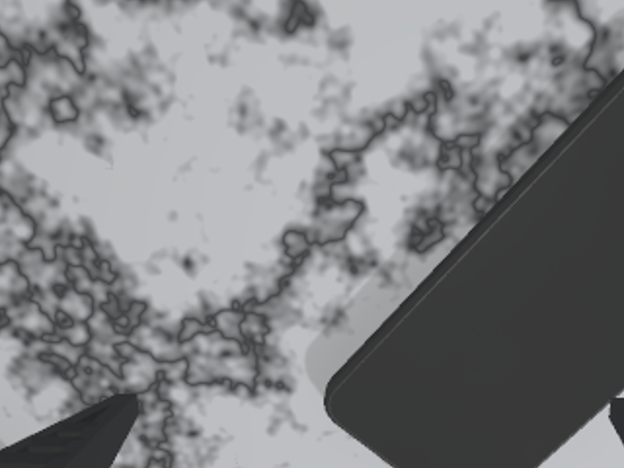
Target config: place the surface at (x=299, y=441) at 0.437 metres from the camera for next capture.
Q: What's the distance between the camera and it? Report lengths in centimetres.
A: Roughly 20 centimeters.
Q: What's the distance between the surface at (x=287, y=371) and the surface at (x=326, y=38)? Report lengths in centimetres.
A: Roughly 10.1 centimeters.
